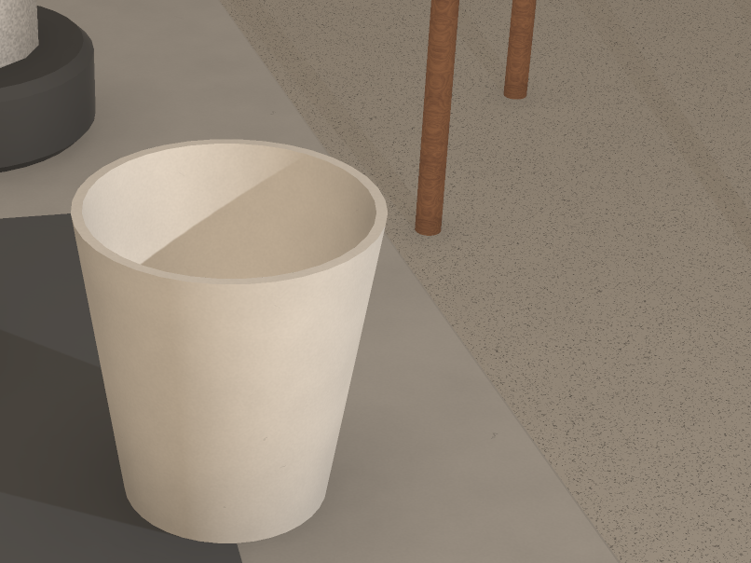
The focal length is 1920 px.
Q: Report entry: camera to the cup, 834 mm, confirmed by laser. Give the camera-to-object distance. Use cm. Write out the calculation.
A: Distance from the camera = 83.4 cm (from the question)
No estimate is needed, so the answer is 83.4 cm.
